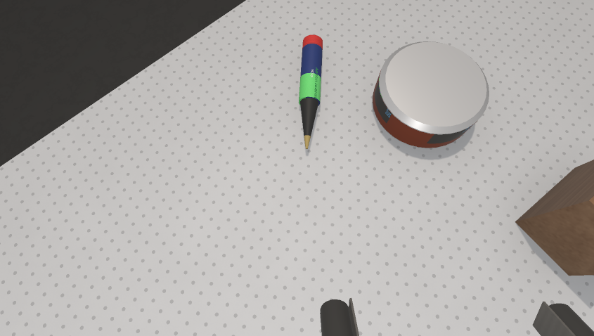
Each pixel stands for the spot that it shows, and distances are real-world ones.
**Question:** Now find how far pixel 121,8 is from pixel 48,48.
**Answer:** 14.1 in or so.

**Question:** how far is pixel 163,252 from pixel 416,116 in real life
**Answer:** My estimate is 8.5 in.

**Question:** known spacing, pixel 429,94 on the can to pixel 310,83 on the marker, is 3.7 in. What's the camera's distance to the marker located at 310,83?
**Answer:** The depth is 10.5 in.

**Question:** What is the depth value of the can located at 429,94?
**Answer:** 9.6 in.

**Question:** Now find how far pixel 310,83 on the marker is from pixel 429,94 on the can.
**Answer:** 3.7 in, as you mentioned.

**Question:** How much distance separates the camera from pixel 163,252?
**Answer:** Depth: 9.5 in.

